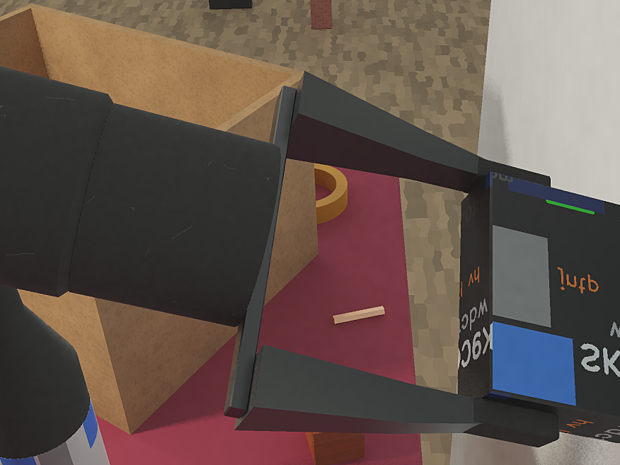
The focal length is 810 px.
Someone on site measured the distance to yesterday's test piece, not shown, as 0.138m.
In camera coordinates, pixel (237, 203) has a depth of 0.259m.
